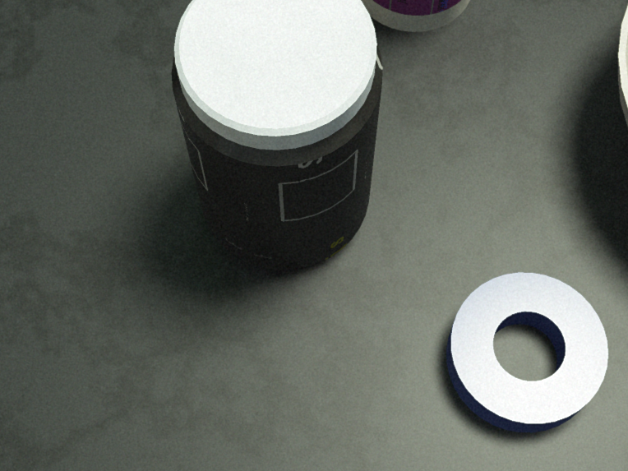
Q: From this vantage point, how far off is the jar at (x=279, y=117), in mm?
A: Close to 389mm.
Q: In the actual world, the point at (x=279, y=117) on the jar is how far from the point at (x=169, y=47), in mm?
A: ~189mm
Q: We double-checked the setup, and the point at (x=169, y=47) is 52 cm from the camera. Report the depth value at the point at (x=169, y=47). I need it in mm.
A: The camera is 520mm from the point at (x=169, y=47).
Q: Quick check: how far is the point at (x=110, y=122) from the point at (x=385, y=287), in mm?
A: Straight line: 149mm.
